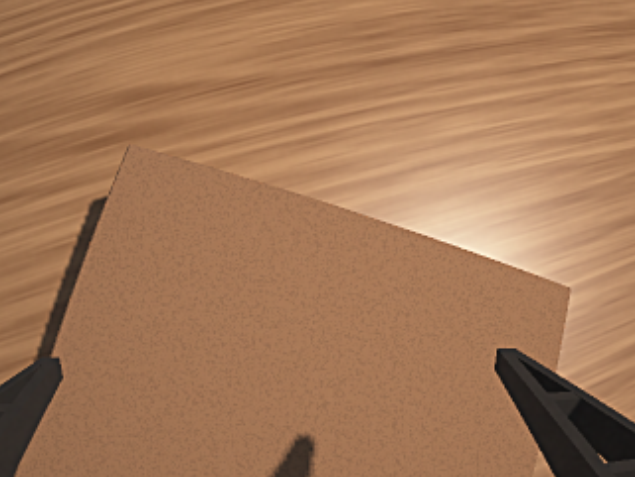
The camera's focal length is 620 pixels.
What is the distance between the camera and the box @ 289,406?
About 20.1 cm.
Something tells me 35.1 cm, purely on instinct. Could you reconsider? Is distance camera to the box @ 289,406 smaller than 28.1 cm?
yes
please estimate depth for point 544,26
About 32.2 cm from the camera.
